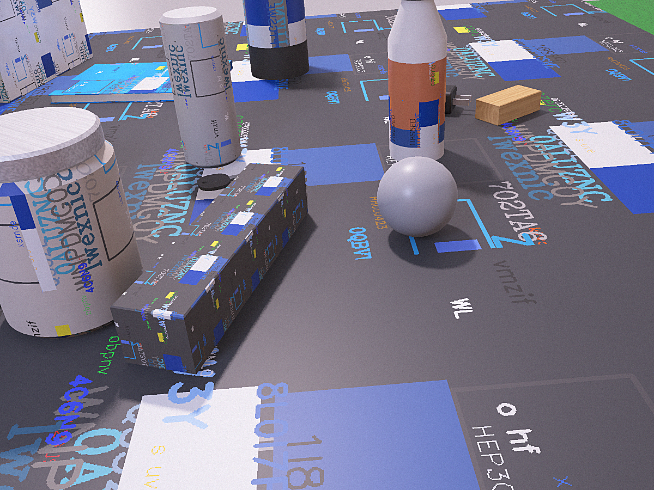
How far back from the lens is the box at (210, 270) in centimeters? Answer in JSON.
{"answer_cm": 37.7}
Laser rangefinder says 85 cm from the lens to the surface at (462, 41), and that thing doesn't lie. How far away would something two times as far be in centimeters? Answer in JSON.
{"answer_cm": 170}
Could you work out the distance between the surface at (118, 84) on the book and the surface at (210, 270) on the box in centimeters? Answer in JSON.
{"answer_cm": 48}
